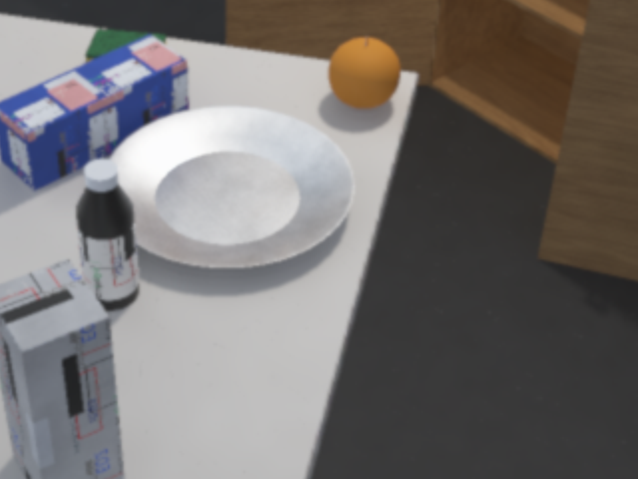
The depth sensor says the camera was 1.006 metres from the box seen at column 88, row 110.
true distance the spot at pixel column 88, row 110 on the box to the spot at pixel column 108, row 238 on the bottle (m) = 0.173
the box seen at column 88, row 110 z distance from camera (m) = 1.006
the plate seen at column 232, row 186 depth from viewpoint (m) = 1.021
